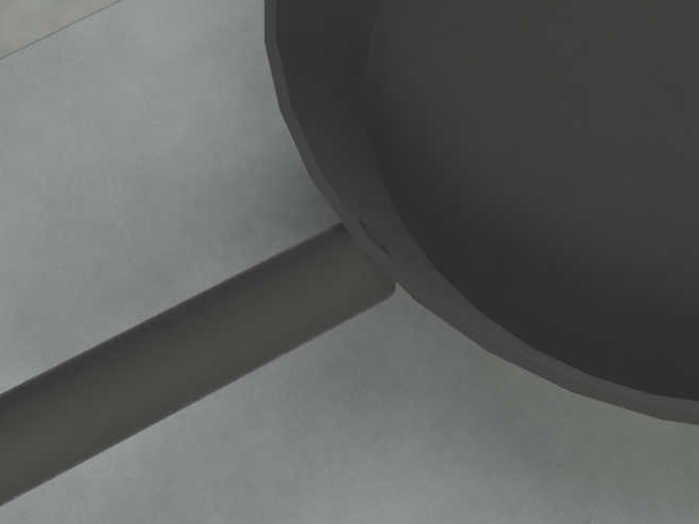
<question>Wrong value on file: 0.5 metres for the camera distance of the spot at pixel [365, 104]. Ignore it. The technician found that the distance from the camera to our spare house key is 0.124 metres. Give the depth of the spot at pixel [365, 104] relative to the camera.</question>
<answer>0.555 metres</answer>
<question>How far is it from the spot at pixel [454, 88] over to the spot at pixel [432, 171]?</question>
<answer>0.028 metres</answer>
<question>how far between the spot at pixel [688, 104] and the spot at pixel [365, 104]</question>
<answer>0.087 metres</answer>
